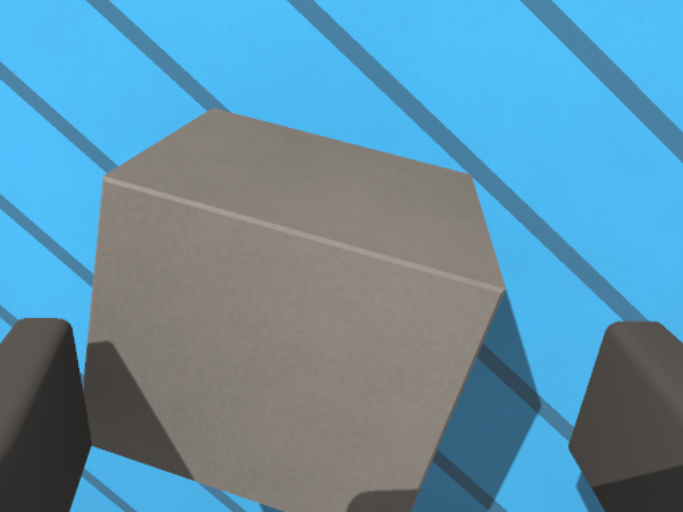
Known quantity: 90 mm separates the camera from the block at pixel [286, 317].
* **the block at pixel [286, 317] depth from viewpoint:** 90 mm.
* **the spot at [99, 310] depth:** 93 mm.
